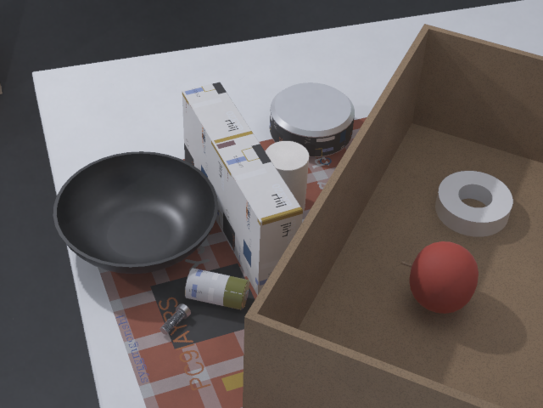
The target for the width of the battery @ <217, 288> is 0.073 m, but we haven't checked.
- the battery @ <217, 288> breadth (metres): 0.026
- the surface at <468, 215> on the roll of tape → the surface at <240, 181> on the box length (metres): 0.224
